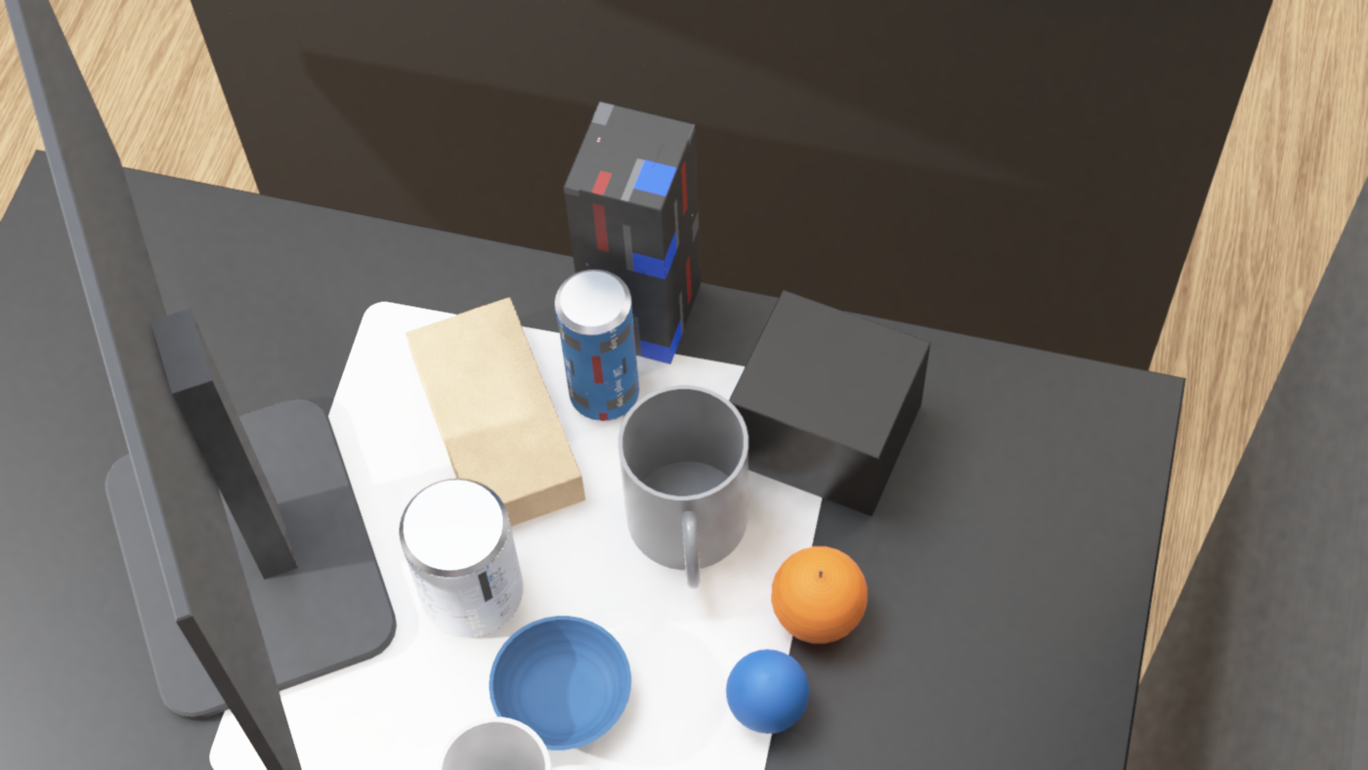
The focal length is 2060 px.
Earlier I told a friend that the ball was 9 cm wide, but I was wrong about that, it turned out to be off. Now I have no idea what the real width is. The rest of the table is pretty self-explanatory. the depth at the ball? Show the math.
Physical size ≈ 5.5 cm
Endpoints: (726, 691), (808, 691)
Apparent size = 808 - 726 = 82 px
Depth = focal length × physical size / apparent size = 2060 × 5.5 / 82 = 138.2 cm
